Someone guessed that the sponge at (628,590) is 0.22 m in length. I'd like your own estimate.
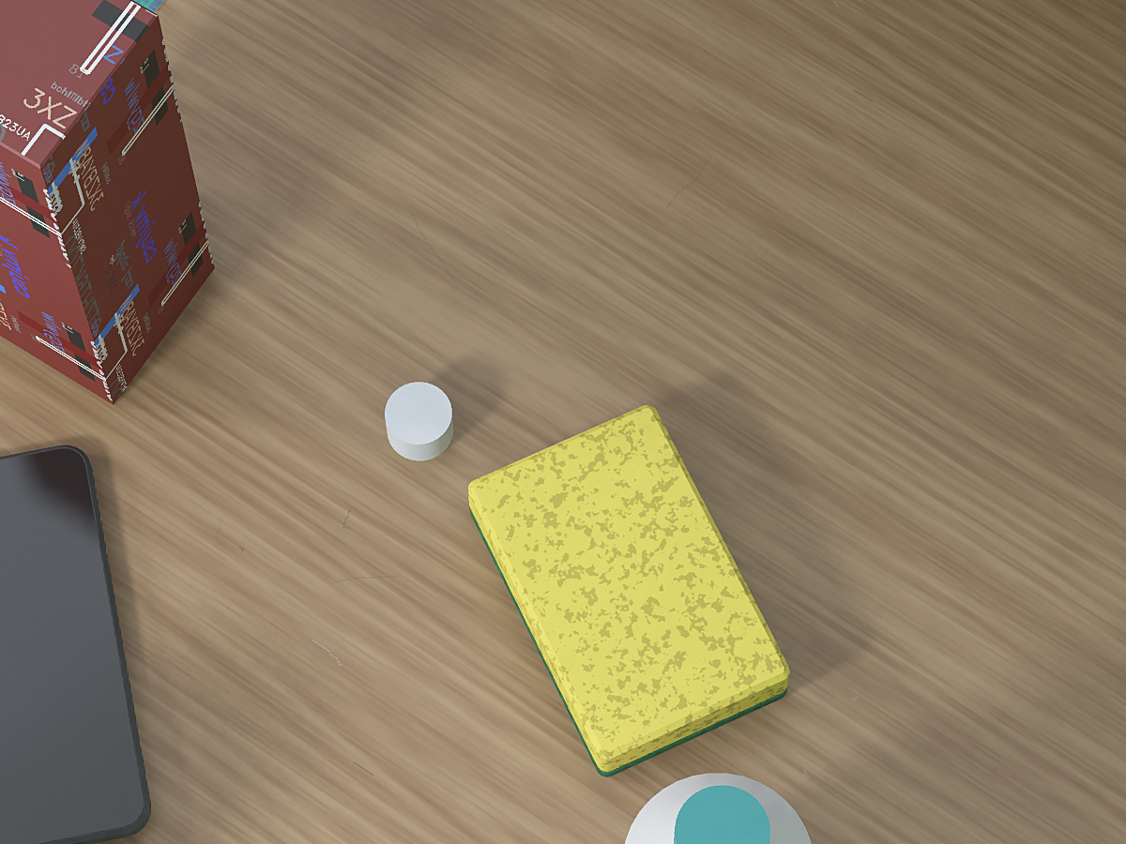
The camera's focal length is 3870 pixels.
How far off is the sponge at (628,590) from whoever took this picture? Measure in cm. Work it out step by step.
True span ~ 11.5 cm
Edges: (557, 444), (700, 734)
Span in the image = sqrt((700 - 557)**2 + (734 - 444)**2) = 323 px
Distance from the camera = focal length * true span / span in the image = 3870 * 11.5 / 323 = 137.8 cm
